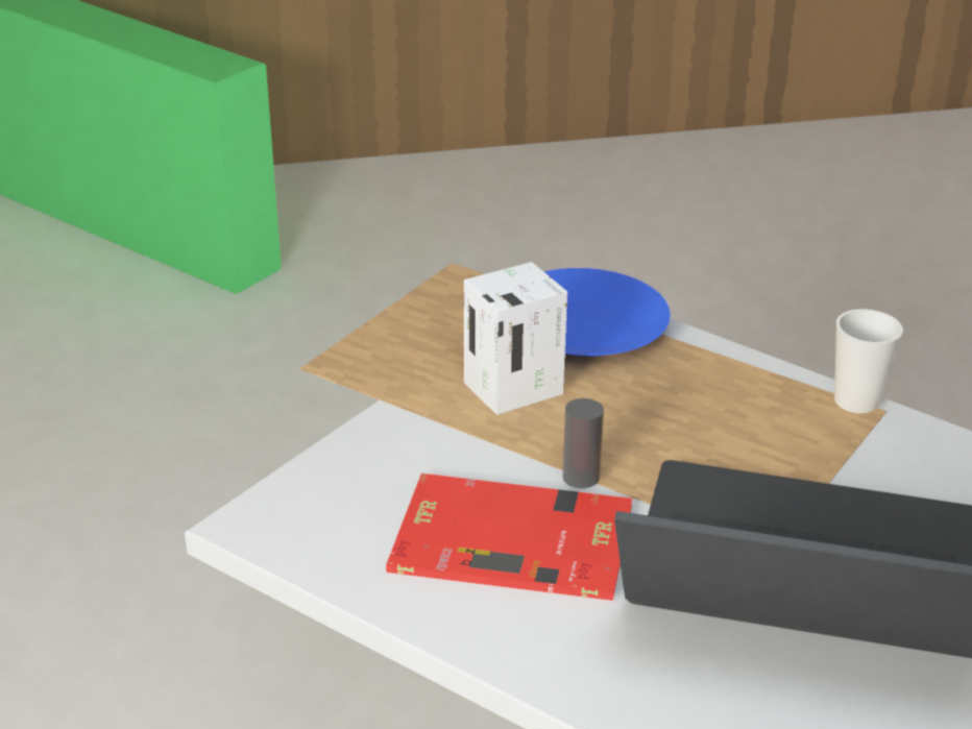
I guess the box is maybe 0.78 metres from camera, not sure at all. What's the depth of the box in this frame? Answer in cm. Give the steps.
True span ≈ 14.3 cm
Opposite edges: (515, 266), (515, 408)
Span in pixels = 408 - 266 = 142 px
Focal length ≈ 1610 px
Distance = focal length * true span / span in pixels = 1610 * 14.3 / 142 = 162.1 cm
